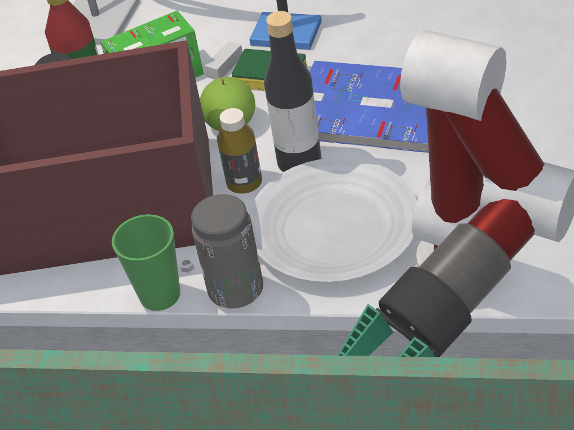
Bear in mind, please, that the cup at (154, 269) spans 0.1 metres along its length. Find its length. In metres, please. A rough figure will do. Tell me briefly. I'll go with the given 0.1 metres.
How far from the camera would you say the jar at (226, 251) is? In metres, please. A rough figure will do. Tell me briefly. 1.1 metres from the camera.
